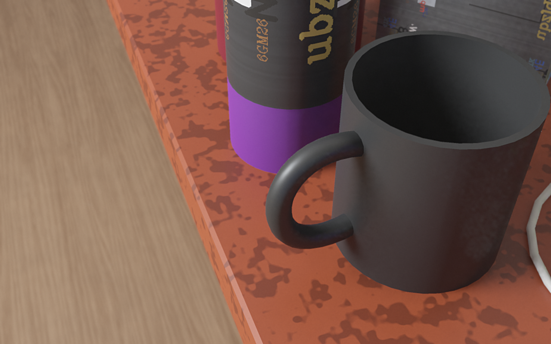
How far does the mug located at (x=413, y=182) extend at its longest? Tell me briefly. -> Estimated 107 mm.
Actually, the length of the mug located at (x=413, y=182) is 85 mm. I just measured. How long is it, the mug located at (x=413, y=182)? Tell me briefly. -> It's 85 mm long.
